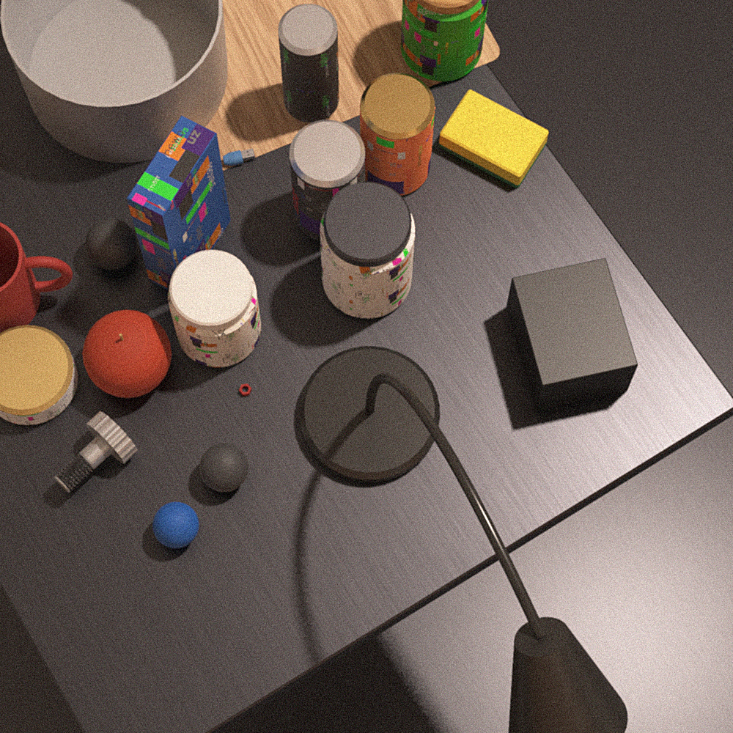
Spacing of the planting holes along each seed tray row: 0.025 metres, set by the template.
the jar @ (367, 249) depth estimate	1.52 metres
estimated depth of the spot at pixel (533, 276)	1.58 metres
